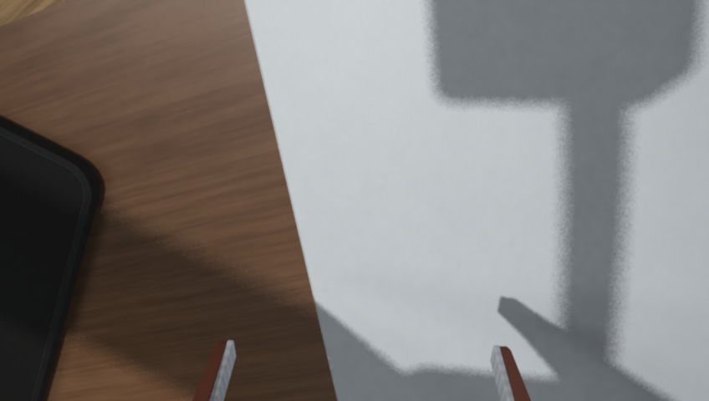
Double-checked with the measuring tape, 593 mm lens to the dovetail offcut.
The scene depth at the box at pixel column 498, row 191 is 137 mm.
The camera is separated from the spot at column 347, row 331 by 162 mm.
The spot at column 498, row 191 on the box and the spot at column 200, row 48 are 98 mm apart.
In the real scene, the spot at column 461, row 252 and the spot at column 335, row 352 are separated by 55 mm, point to point.
